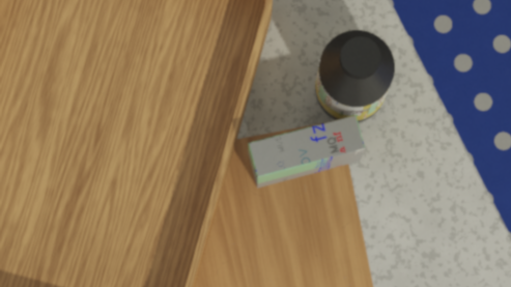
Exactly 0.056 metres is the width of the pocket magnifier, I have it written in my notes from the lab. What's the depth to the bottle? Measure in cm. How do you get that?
True span ≈ 5.7 cm
Opposite edges: (318, 69), (391, 83)
Span in pixels = √((391 − 318)² + (83 − 69)²) = 74 px
Focal length ≈ 1780 px
Depth = focal length × true span ÷ span in pixels = 1780 × 5.7 ÷ 74 = 137.1 cm
